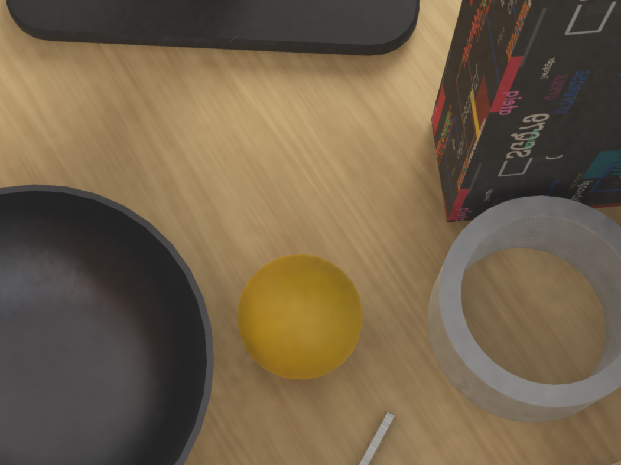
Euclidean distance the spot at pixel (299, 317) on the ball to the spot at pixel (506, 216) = 10.4 centimetres
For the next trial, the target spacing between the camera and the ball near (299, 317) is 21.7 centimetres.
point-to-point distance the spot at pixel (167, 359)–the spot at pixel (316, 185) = 11.6 centimetres
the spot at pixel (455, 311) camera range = 43.4 centimetres
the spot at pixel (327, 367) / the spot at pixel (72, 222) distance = 13.7 centimetres
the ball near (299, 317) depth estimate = 42.6 centimetres
